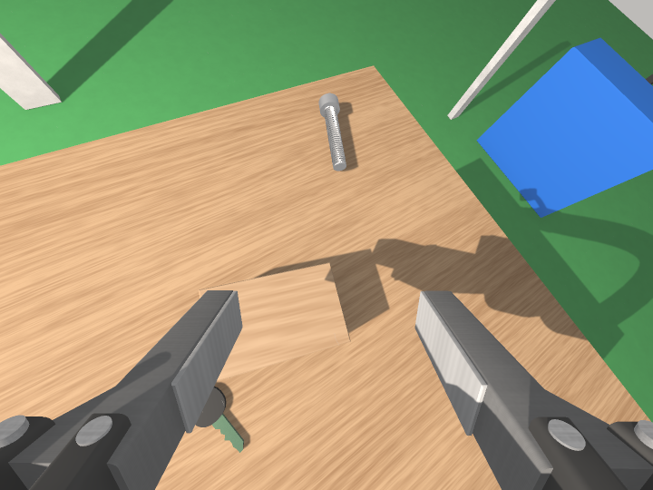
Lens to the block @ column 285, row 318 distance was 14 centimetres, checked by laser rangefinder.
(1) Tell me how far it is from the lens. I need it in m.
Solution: 0.14
